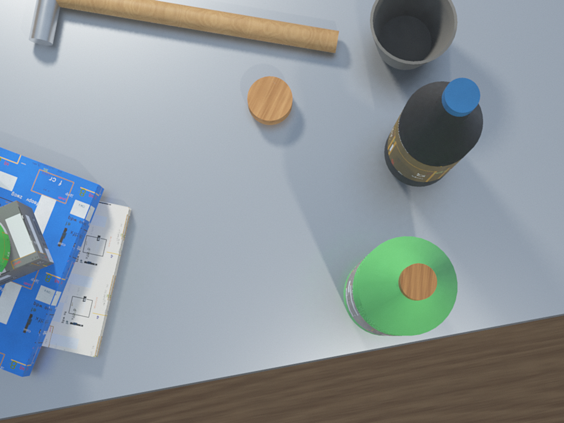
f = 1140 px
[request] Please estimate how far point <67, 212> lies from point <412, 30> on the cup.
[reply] 42.7 cm.
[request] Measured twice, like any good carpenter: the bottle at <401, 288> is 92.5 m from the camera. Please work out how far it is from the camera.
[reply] 92.5 m can't be right. It looks like about 92.5 cm.
